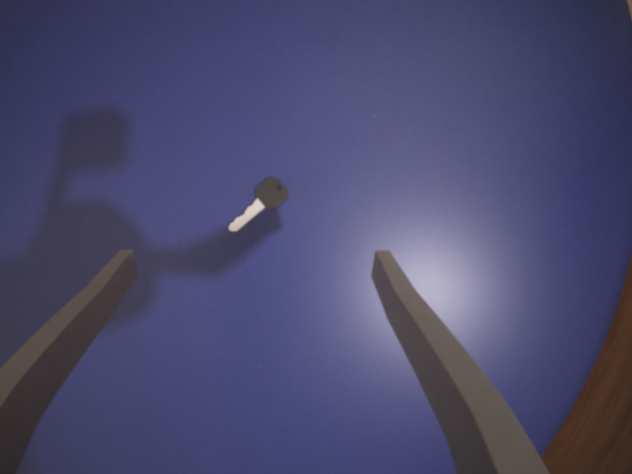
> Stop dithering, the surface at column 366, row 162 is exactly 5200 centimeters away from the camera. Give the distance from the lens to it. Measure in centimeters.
I think there's been a mix-up: it looks like 22.2 centimeters, not 5200 centimeters.
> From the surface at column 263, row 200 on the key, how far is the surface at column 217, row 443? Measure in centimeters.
20.4 centimeters.
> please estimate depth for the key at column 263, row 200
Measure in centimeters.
21.5 centimeters.
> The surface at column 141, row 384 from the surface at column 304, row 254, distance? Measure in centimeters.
17.3 centimeters.
